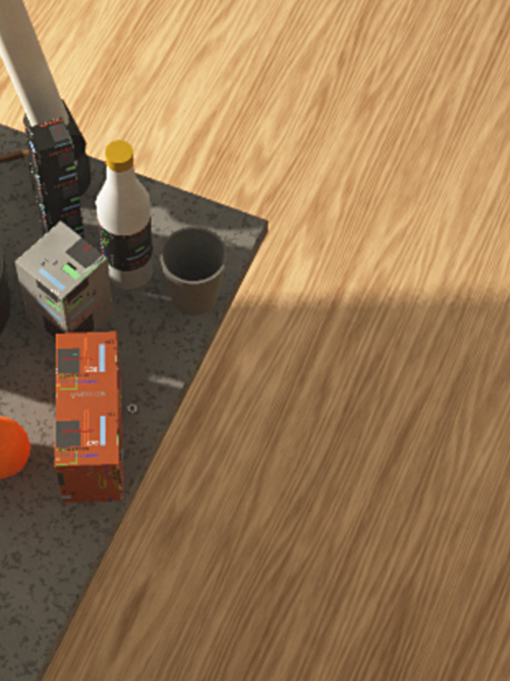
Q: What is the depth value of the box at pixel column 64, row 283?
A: Approximately 1.66 meters.
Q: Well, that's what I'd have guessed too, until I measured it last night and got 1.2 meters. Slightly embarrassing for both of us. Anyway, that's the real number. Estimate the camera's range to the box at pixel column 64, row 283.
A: 1.2 meters.
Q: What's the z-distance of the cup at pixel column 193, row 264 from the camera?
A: Approximately 1.29 meters.
